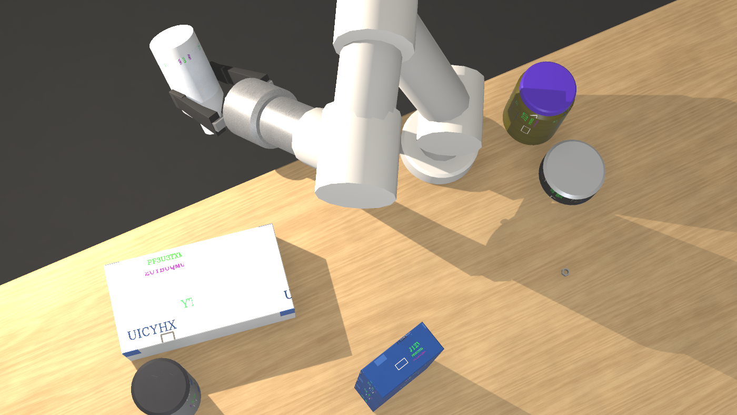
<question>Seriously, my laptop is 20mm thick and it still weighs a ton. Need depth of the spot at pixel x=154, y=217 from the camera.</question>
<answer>1885mm</answer>
